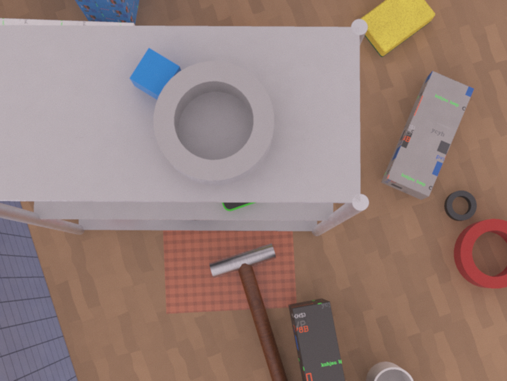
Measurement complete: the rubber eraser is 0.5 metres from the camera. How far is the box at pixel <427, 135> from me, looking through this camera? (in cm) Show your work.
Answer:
True span ≈ 20.2 cm
Endpoints: (403, 192), (451, 79)
Span in the image = √((451 − 403)² + (192 − 79)²) = 123 px
Focal length ≈ 850 px
Distance = focal length × true span / span in the image = 850 × 20.2 / 123 = 139.6 cm
